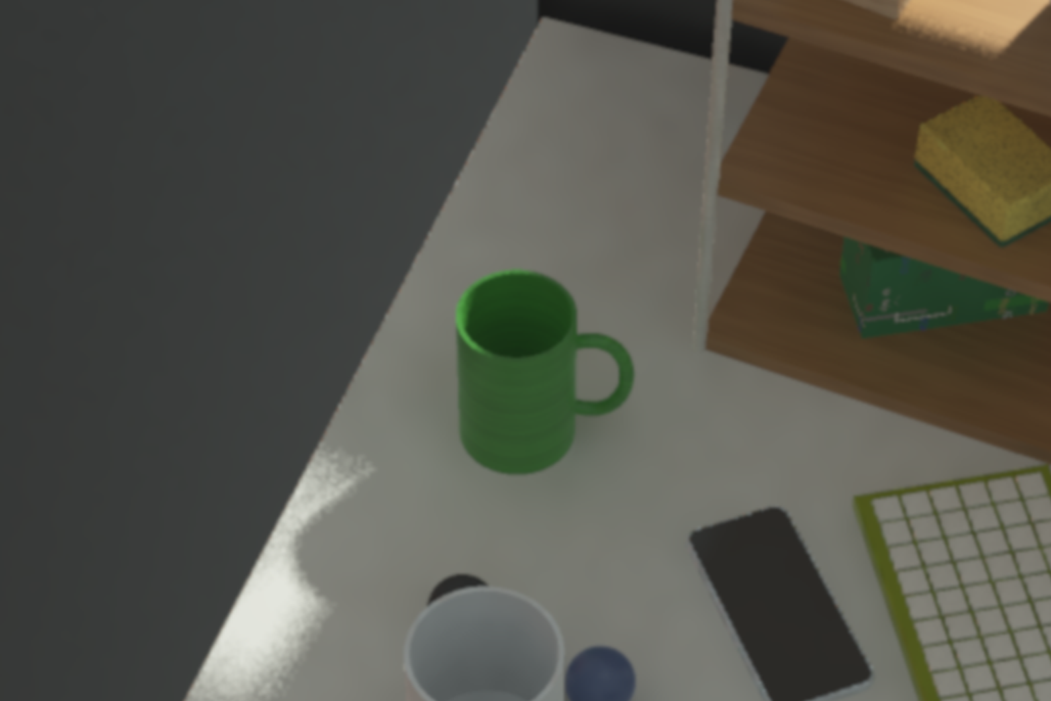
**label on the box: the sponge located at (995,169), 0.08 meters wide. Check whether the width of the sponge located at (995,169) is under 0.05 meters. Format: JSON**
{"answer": false}

